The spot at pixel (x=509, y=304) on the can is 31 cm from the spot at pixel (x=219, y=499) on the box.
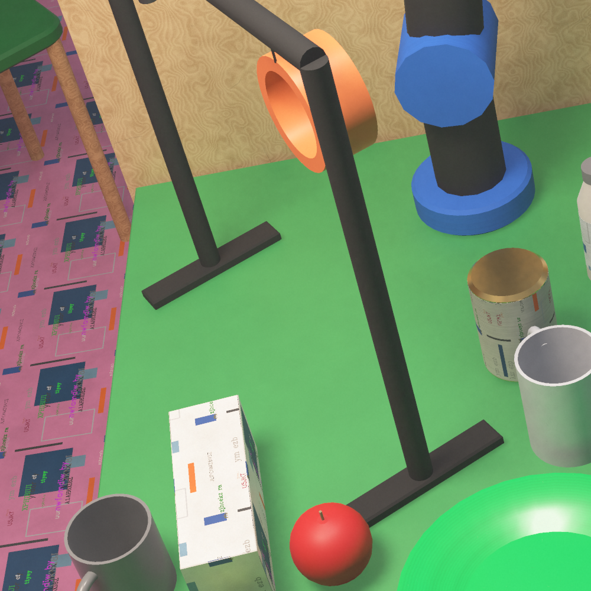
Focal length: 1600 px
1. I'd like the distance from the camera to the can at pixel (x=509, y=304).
about 143 cm
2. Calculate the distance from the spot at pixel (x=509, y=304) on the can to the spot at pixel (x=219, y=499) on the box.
31 cm
